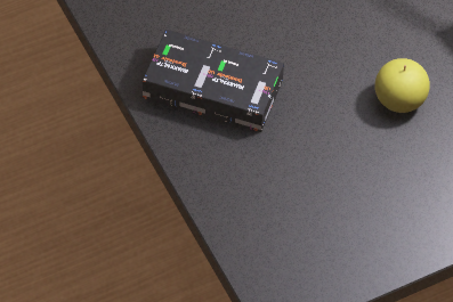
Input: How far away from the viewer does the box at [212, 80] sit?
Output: 2.63 m
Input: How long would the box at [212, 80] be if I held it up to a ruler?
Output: 0.17 m
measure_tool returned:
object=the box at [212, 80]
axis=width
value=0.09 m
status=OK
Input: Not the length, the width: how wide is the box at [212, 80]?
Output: 0.09 m
